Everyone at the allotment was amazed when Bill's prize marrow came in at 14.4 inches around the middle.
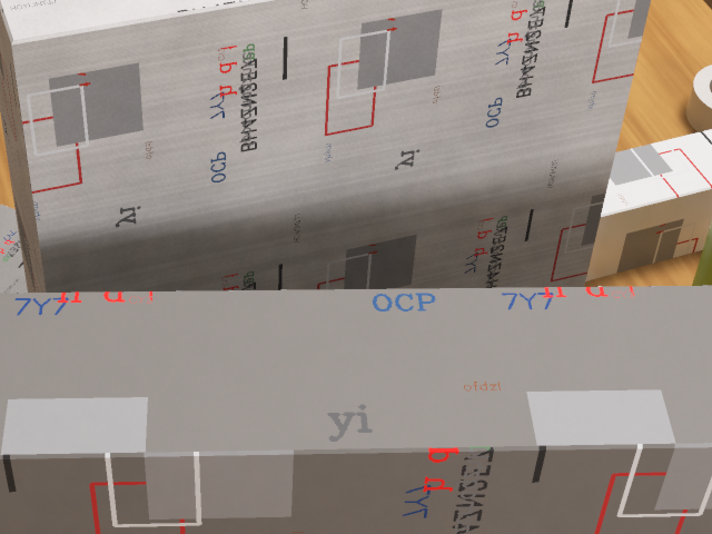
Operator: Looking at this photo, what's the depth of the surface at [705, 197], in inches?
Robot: 27.2
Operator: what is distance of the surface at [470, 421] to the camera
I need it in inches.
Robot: 14.4
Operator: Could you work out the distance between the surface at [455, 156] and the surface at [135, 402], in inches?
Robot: 5.7
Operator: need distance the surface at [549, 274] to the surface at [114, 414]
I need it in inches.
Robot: 8
